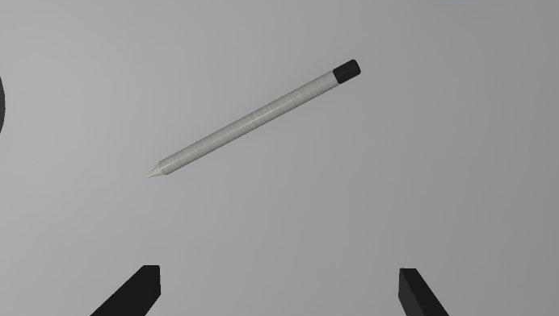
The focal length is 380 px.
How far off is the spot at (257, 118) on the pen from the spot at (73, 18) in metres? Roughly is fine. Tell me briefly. Straight line: 0.11 m.
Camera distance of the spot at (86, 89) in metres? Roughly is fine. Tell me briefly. Roughly 0.22 m.
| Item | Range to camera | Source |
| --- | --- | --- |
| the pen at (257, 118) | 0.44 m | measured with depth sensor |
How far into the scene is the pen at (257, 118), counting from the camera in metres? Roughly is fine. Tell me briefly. That's given as 0.44 m.
